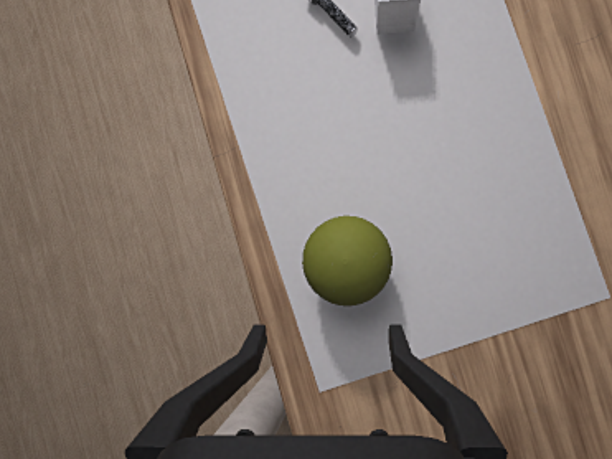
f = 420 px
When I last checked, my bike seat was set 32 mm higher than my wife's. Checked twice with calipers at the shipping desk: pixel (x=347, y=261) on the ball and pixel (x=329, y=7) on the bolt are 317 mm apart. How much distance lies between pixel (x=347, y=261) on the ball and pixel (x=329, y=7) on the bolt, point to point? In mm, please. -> 317
